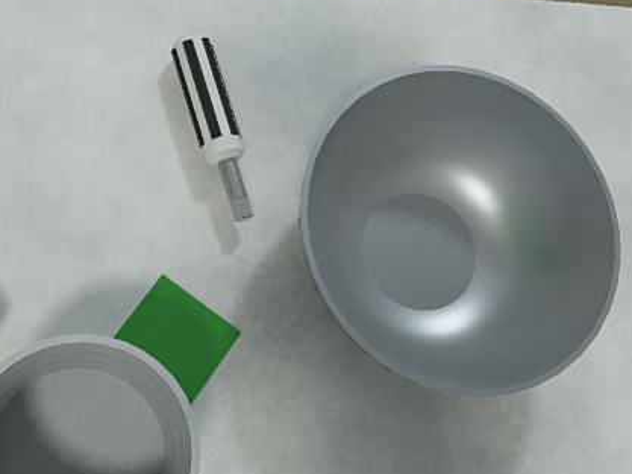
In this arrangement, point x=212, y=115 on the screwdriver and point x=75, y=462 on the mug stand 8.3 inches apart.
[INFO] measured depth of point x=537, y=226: 21 inches
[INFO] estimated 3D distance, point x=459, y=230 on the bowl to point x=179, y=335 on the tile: 7.5 inches
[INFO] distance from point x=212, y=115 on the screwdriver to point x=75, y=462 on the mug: 8.3 inches
